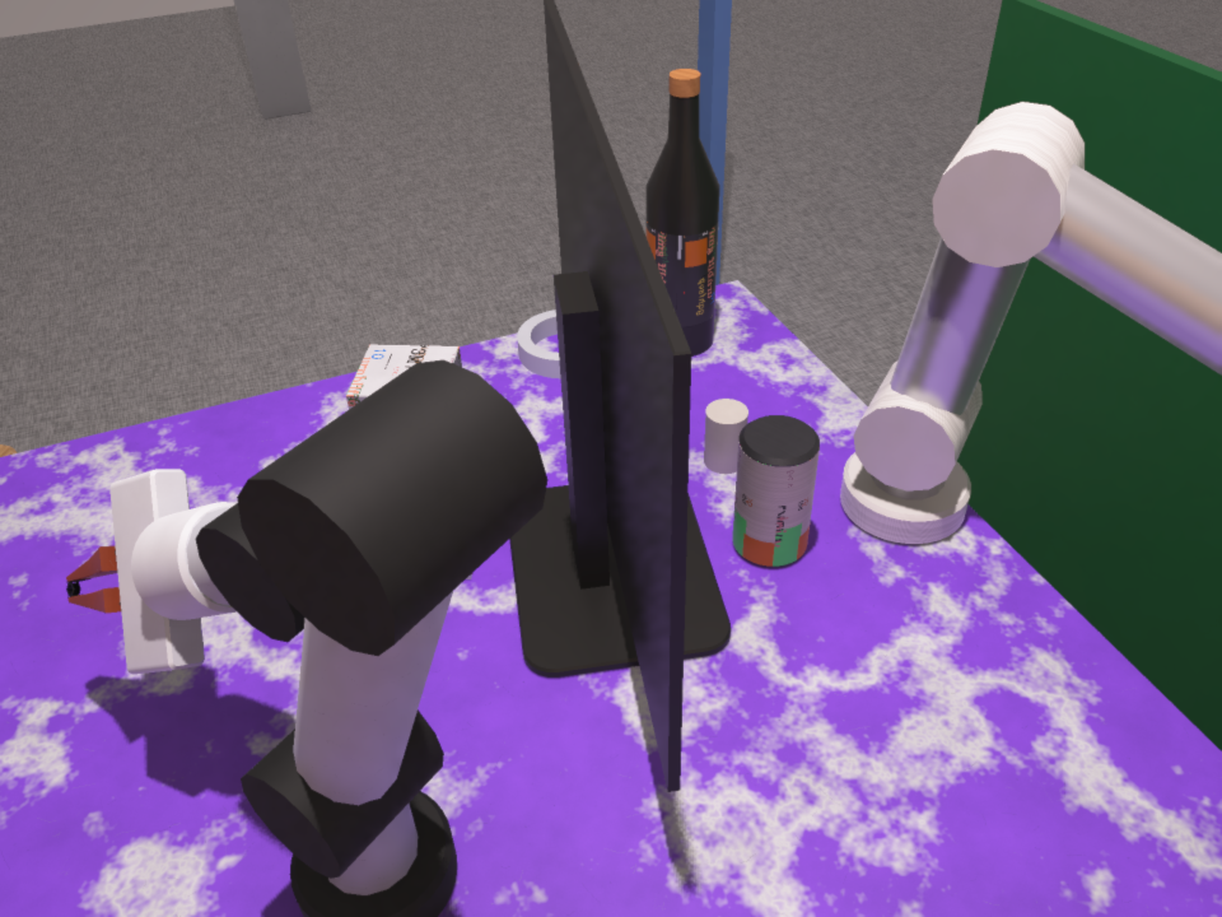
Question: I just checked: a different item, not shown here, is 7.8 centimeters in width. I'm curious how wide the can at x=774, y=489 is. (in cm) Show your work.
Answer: Depth ≈ 85.5 cm
Endpoints: (736, 488), (813, 493)
Size in the image = √((813 − 736)² + (493 − 488)²) = 77 px
Focal length ≈ 1030 px
True size = depth × size in the image ÷ focal length = 85.5 × 77 ÷ 1030 = 6.4 cm
